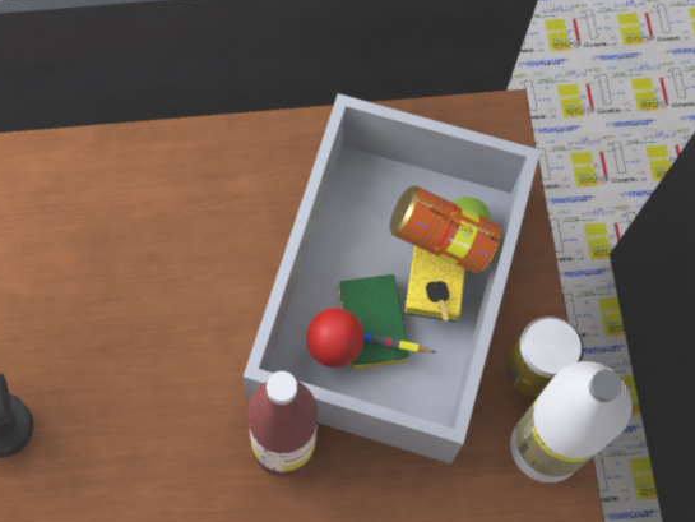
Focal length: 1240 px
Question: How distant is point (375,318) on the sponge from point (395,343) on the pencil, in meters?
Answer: 0.05

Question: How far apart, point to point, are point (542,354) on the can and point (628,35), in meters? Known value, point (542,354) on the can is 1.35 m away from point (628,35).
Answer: 1.35

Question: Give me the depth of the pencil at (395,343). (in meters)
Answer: 1.53

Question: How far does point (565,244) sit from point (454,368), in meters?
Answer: 0.96

